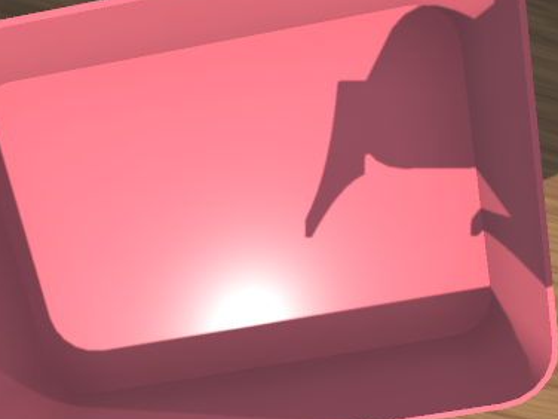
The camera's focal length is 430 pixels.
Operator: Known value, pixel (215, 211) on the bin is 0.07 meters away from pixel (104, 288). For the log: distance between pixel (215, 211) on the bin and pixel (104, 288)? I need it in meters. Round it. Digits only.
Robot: 0.07
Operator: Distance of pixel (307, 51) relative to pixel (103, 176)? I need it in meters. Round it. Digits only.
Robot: 0.11
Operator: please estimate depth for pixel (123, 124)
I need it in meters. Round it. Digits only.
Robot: 0.22
